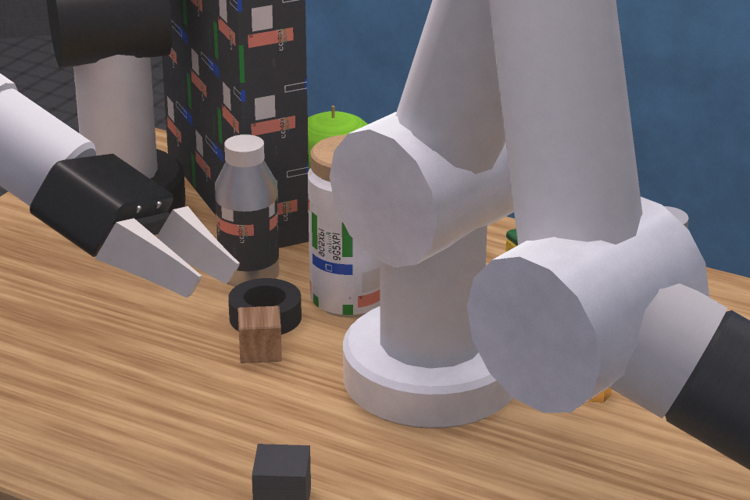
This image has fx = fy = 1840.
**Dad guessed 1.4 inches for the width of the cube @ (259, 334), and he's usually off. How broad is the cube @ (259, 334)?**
1.2 inches

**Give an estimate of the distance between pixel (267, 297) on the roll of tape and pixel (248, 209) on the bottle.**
2.7 inches

